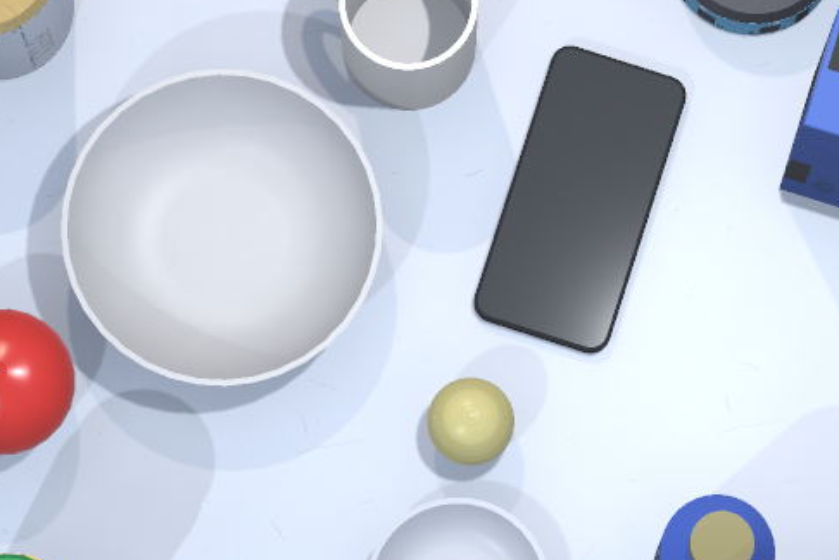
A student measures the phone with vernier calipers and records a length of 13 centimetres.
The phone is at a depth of 224 centimetres.
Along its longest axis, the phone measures 13 centimetres.
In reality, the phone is 6 centimetres wide.
